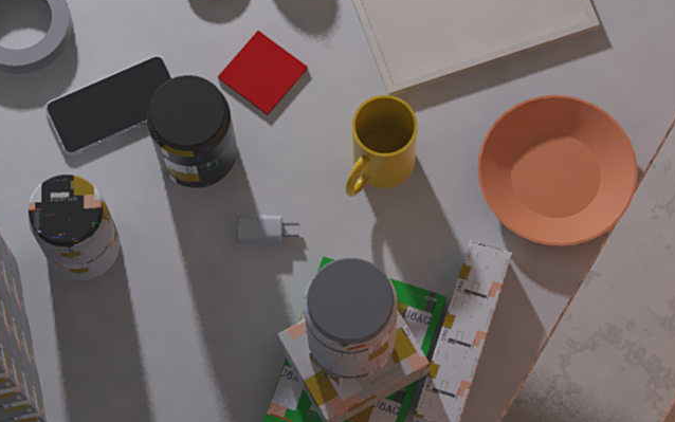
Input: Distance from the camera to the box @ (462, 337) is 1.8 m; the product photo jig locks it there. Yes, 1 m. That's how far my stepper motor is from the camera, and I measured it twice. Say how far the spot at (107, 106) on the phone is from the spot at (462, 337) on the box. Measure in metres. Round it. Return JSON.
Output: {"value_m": 0.4}
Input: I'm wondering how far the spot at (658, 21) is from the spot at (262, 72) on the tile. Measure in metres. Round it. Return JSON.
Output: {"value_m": 0.4}
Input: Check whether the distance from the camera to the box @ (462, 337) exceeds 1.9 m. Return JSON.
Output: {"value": false}
